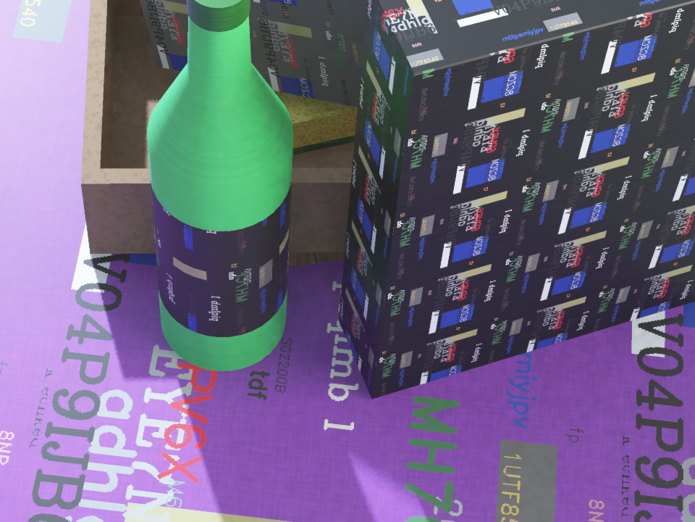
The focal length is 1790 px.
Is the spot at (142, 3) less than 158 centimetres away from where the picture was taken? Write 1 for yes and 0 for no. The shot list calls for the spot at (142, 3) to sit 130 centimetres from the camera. 1.
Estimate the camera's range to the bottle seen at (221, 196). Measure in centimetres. About 91.4 centimetres.
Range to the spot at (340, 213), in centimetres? About 108 centimetres.
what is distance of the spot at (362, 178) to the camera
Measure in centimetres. About 94.1 centimetres.
